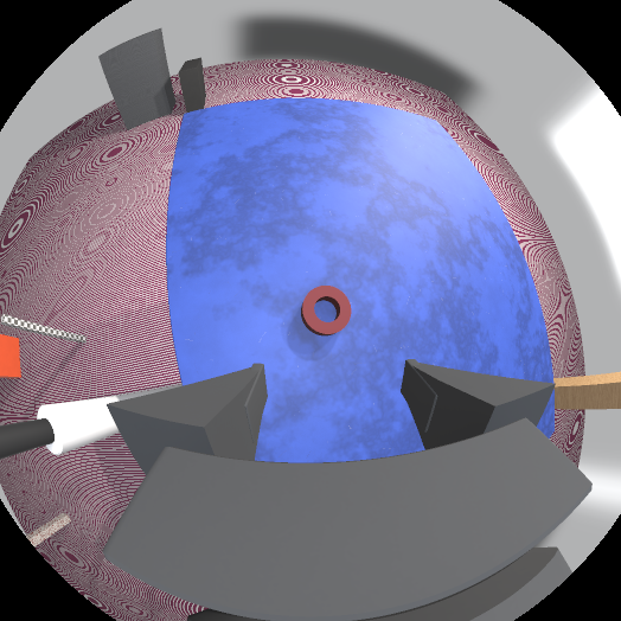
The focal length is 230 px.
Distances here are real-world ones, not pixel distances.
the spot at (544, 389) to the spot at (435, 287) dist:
326 millimeters
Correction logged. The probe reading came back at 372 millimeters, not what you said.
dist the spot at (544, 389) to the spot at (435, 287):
372 millimeters
